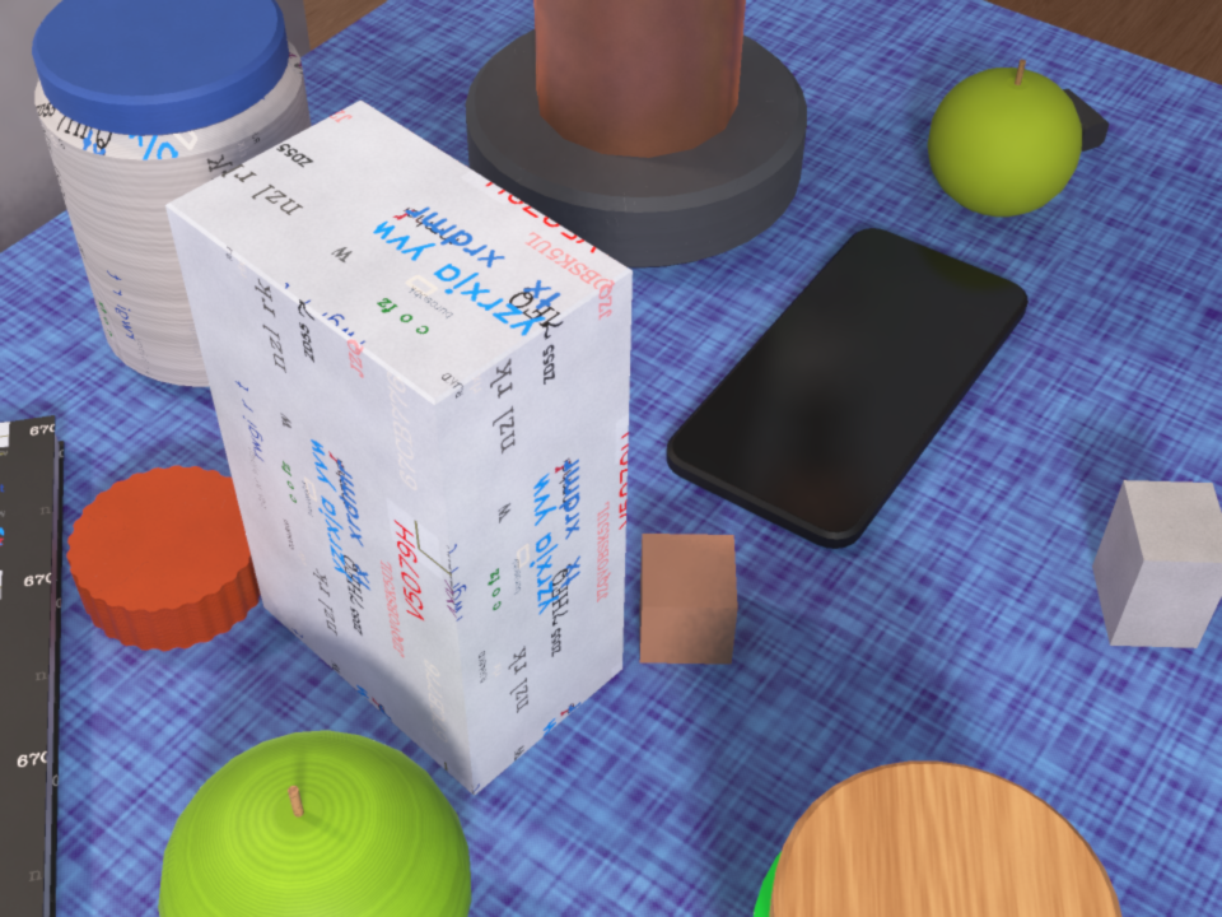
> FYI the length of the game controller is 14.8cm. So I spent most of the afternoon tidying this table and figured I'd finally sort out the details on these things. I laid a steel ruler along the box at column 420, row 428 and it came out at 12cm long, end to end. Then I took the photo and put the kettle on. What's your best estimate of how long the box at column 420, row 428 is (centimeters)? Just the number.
12
